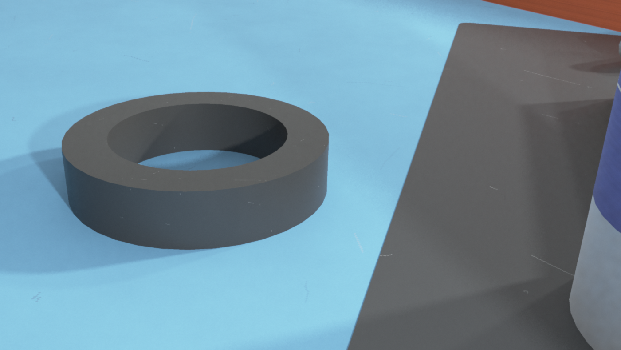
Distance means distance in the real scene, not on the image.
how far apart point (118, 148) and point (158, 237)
7 cm
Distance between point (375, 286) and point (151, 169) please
9 cm
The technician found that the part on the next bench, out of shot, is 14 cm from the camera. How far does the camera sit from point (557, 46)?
54 cm
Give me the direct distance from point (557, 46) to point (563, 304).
36 cm
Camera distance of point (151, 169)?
26 cm
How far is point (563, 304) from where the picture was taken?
23 cm
